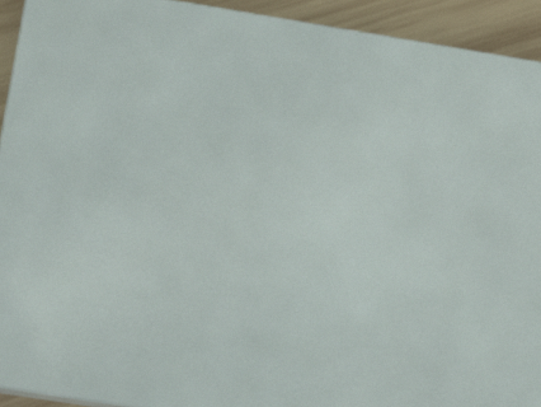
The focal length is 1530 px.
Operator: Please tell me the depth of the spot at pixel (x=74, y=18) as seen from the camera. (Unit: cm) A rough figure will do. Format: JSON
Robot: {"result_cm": 53}
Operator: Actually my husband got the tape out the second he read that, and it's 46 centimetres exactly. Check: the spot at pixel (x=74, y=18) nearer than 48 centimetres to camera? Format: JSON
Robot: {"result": true}
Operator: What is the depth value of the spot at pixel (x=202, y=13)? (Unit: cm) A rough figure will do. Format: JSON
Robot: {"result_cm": 46}
